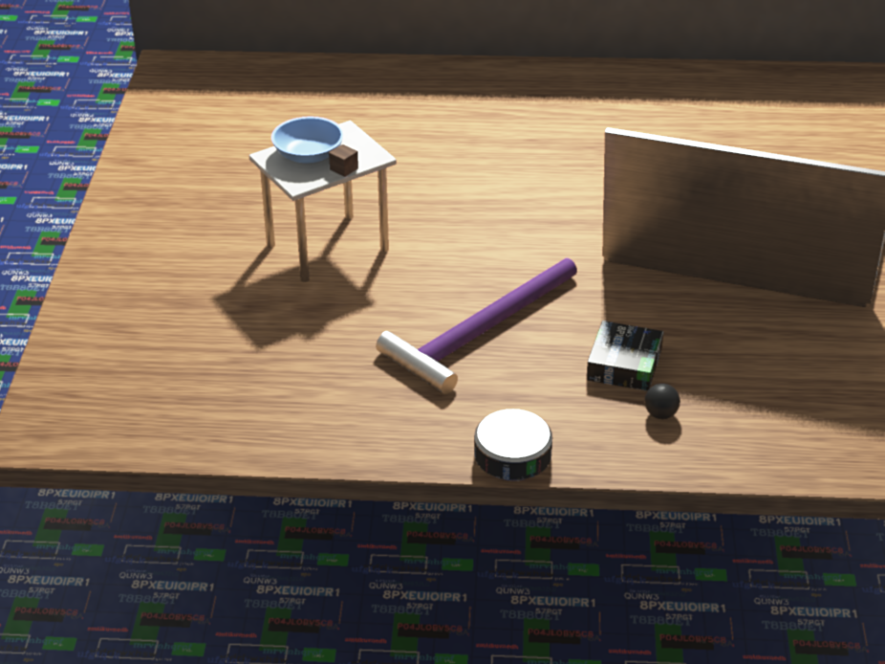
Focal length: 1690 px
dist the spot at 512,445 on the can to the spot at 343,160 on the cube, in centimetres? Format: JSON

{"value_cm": 44}

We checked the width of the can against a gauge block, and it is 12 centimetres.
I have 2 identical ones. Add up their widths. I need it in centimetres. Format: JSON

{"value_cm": 24}

